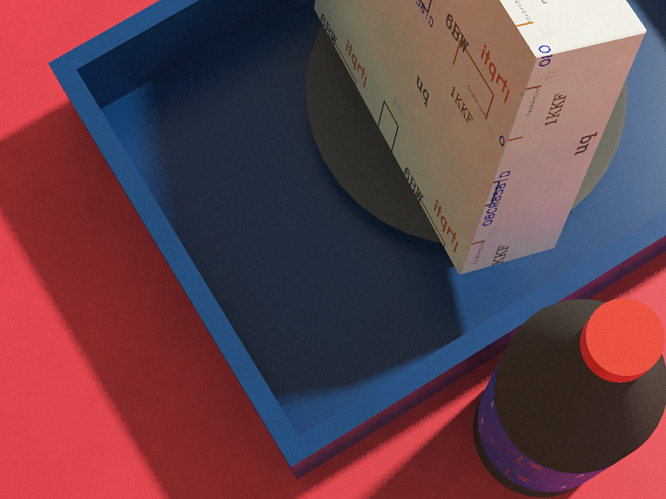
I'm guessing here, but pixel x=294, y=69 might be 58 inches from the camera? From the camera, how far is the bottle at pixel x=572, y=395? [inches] 25.7 inches
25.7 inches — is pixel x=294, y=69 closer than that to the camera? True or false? false
